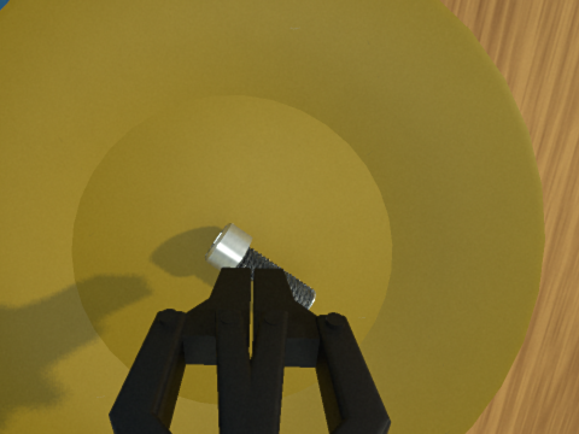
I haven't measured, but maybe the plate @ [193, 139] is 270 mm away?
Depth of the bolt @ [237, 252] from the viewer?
115 mm
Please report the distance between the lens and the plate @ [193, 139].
124 mm
